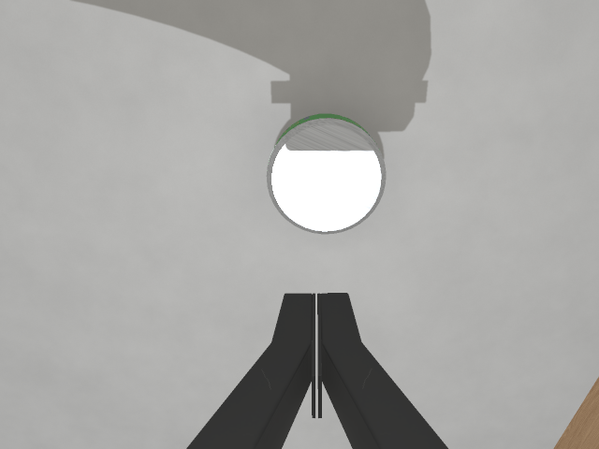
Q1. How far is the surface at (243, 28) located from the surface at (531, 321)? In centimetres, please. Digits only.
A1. 34.6

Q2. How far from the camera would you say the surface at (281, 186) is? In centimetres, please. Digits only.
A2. 28.5

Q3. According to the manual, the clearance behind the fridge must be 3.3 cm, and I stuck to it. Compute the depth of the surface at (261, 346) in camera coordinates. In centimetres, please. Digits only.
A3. 38

